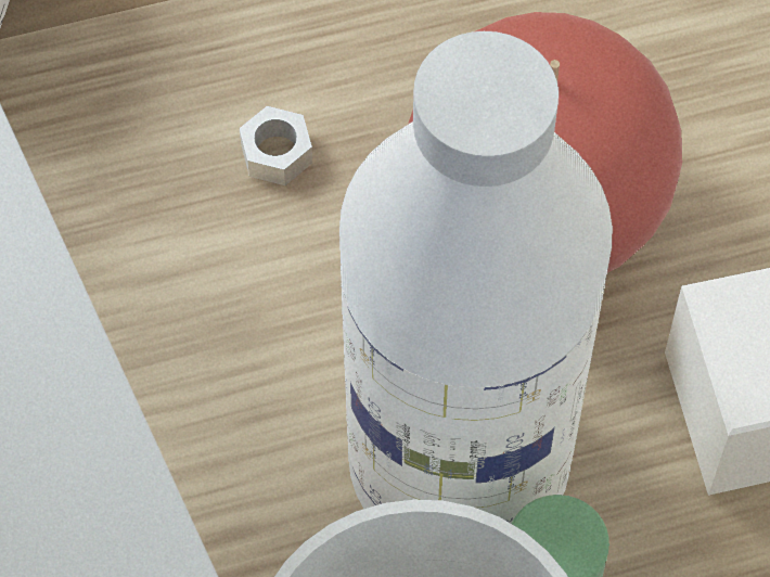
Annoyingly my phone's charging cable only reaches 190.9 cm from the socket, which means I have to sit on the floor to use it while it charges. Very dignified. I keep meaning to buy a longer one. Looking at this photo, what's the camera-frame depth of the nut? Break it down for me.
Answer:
True size: about 2.0 cm
Opposite edges: (243, 153), (308, 137)
Apparent size = sqrt((308 - 243)^2 + (153 - 137)^2) = 67 px
Focal length: about 2340 px
Depth = focal length * true size / apparent size = 2340 * 2.0 / 67 = 69.9 cm
